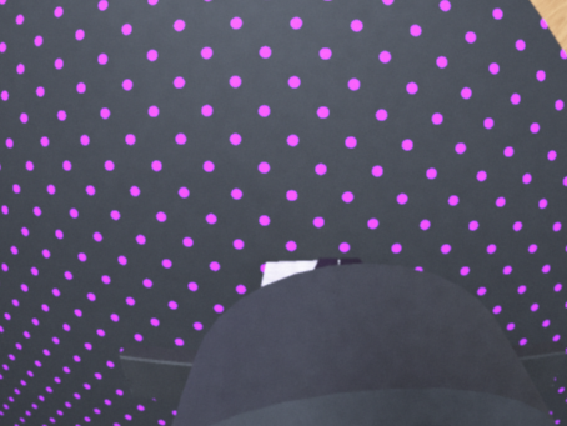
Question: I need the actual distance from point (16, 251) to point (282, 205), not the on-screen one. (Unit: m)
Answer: 0.165m

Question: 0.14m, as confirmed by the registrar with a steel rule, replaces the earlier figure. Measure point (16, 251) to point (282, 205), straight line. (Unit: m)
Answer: It comes to 0.14m.

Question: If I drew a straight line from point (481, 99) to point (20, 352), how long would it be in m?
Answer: Straight line: 0.278m.

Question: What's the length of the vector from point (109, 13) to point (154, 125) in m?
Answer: Straight line: 0.049m.

